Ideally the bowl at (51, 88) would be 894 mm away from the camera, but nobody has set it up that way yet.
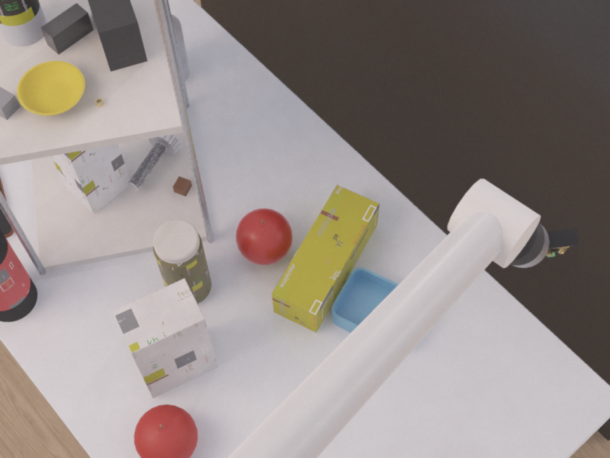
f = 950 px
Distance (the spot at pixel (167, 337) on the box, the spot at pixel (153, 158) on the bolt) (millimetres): 371
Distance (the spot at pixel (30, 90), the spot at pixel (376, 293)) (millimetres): 555
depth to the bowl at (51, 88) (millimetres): 1190
